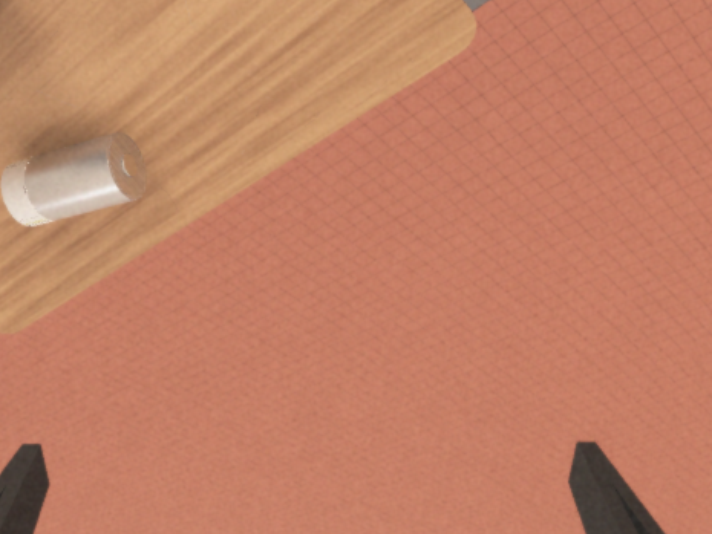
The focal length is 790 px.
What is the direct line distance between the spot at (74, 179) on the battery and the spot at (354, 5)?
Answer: ~150 mm.
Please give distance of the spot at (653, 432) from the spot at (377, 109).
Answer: ~1475 mm.
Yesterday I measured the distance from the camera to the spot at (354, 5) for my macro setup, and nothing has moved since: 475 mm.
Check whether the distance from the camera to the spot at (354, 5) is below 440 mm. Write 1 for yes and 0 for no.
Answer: 0
